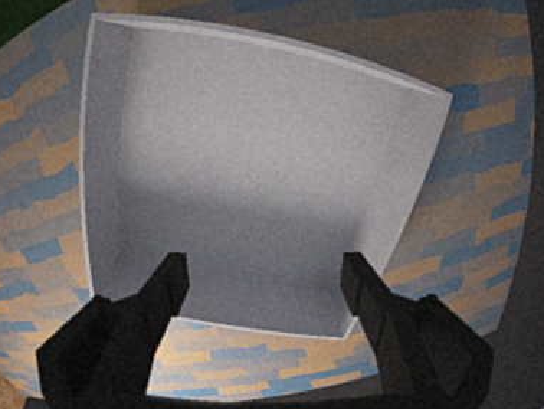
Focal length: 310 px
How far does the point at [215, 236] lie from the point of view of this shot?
35.3 cm

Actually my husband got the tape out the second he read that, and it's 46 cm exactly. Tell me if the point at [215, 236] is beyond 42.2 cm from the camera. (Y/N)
Y

